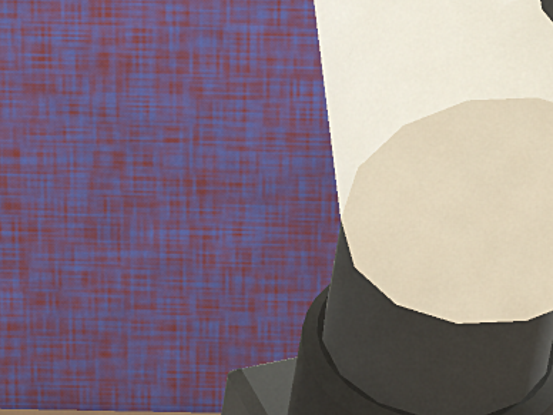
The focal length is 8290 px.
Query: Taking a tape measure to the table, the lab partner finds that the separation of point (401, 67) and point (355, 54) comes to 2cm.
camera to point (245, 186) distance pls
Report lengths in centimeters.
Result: 239cm from the camera.
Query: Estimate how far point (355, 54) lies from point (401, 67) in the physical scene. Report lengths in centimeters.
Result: 2cm
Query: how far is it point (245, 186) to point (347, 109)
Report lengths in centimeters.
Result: Straight line: 57cm.
